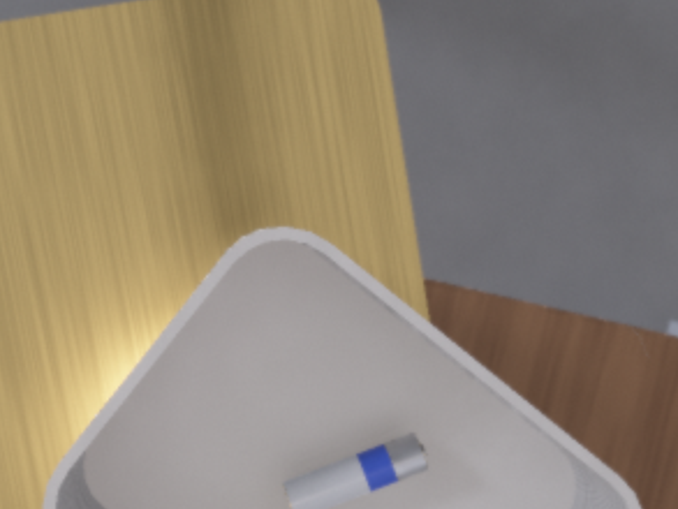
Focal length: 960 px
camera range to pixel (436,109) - 1061 millimeters.
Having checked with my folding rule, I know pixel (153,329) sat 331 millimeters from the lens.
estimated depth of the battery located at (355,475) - 323 millimeters.
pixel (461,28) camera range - 1038 millimeters.
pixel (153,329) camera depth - 331 millimeters.
